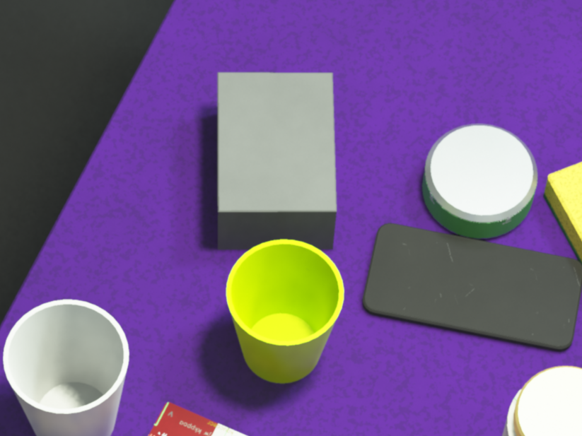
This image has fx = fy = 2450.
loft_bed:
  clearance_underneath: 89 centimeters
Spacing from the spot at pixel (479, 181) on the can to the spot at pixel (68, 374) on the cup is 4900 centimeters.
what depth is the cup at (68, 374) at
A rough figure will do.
Roughly 178 centimeters.

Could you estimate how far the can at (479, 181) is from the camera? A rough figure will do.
About 184 centimeters from the camera.

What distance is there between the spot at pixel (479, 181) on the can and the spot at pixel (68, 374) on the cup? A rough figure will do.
It looks closer to 34 centimeters, so I'd double-check that 4900 centimeters.

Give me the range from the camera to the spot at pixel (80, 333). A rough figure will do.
Somewhere near 173 centimeters.

